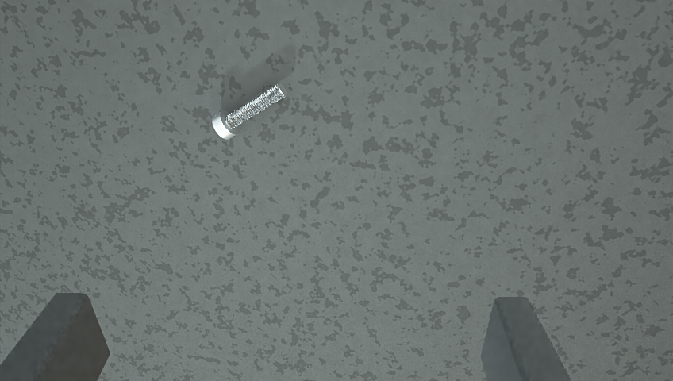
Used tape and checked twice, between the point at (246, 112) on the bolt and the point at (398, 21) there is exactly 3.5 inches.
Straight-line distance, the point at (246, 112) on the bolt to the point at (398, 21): 3.5 inches.
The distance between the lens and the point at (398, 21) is 9.3 inches.
